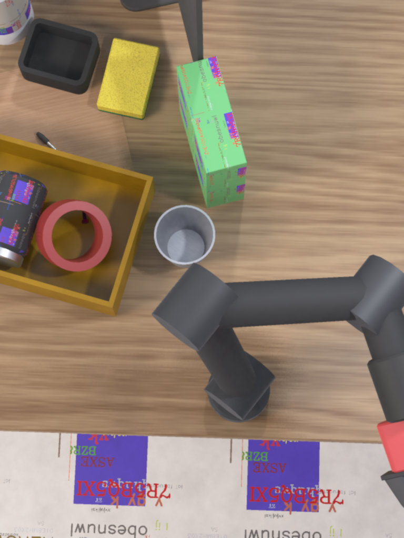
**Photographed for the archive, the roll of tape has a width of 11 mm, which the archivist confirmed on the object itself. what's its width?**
That 11 mm doesn't fit this picture. I'd estimate 11 cm.

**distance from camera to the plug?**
202 cm

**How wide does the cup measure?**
9 cm

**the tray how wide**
11 cm

